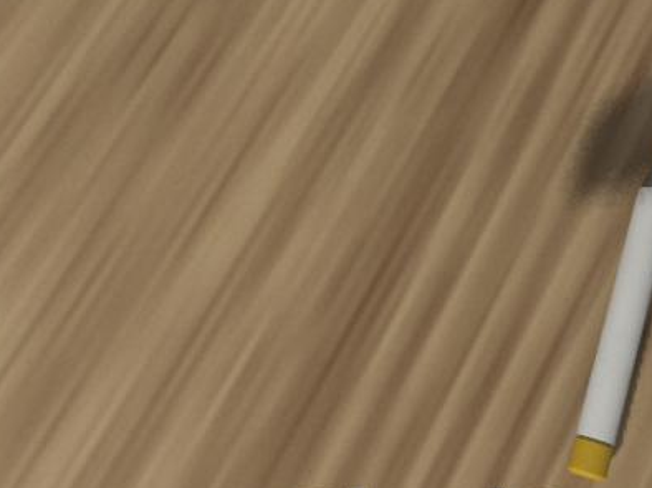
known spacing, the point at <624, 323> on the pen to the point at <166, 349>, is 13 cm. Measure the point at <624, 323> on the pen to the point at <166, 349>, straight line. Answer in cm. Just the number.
13
